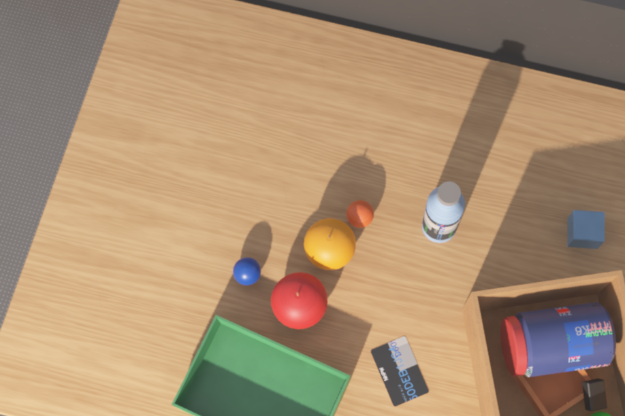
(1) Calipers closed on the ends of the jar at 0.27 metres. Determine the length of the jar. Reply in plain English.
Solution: The true length of the jar, not its pixel size, is 0.27 metres.
